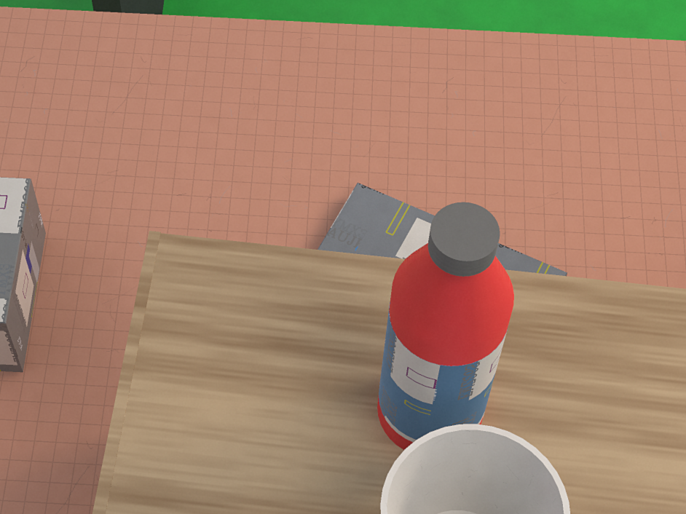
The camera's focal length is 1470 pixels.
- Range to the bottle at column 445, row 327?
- around 66.1cm
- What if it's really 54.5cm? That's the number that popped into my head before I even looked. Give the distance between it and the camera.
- around 66.1cm
